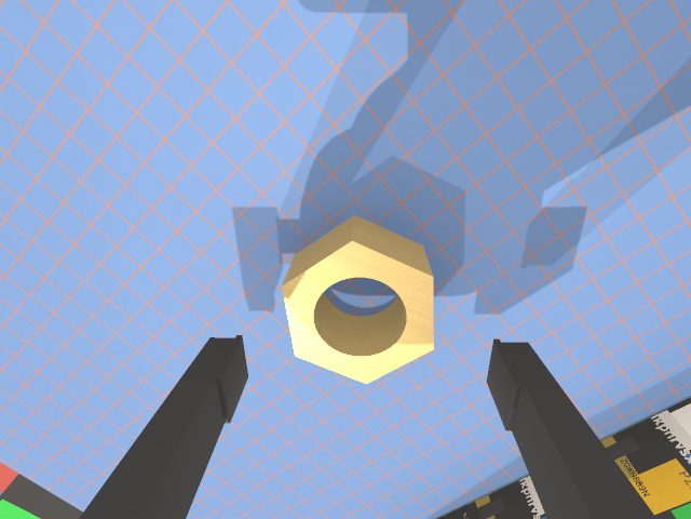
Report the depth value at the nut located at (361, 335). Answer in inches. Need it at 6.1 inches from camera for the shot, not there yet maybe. 4.6 inches
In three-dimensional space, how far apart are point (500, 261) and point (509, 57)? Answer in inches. 2.1 inches
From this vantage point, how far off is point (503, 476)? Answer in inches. 6.1 inches
